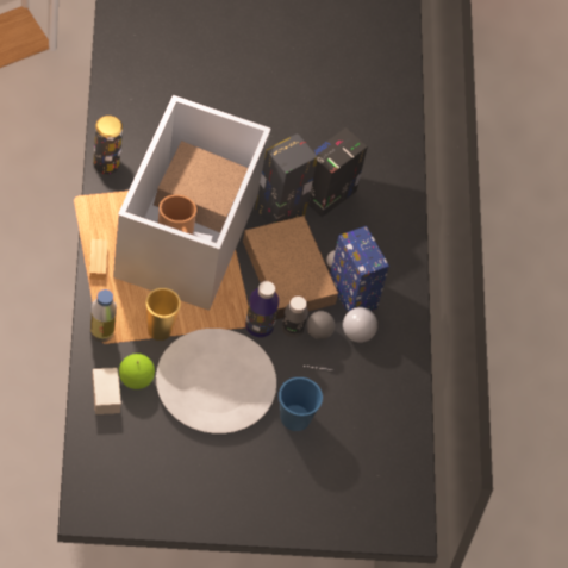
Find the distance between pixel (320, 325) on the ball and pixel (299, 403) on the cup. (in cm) About 16cm
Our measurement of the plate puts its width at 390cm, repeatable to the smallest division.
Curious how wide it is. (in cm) It looks closer to 23cm, so I'd double-check that 390cm.
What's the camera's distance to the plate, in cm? About 423cm
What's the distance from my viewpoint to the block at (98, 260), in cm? About 432cm
